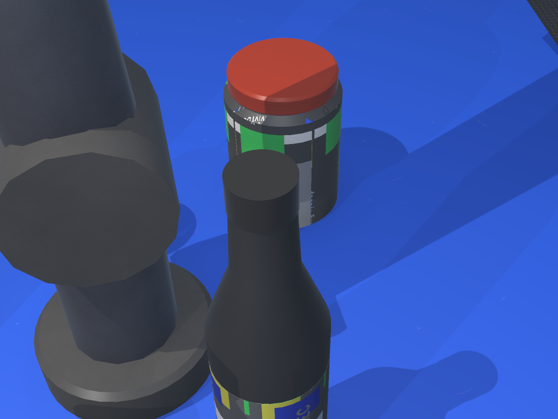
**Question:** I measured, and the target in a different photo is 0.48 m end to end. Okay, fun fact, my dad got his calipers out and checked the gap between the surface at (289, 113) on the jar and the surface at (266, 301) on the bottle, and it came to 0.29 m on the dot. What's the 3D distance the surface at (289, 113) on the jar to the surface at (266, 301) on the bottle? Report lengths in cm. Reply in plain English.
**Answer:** According to the information above, 29cm.

